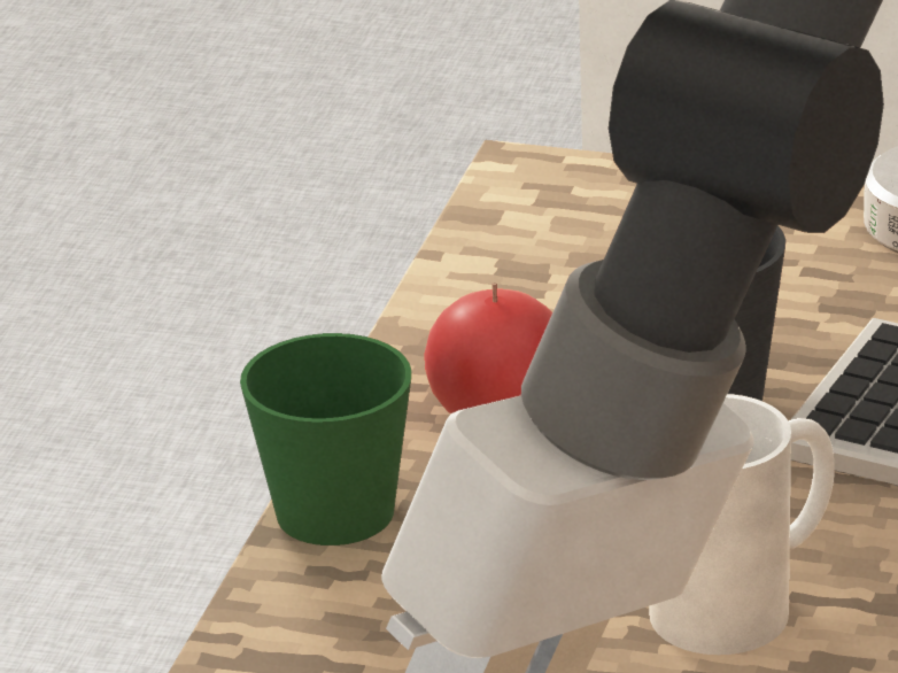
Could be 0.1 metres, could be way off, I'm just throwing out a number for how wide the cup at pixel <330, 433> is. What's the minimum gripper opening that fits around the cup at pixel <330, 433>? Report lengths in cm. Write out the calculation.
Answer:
Distance: about 171.2 cm
Opposite edges: (260, 457), (406, 418)
Apparent size = sqrt((406 - 260)^2 + (457 - 418)^2) = 151 px
Focal length: about 3600 px
True size = distance * apparent size / focal length = 171.2 * 151 / 3600 = 7.2 cm
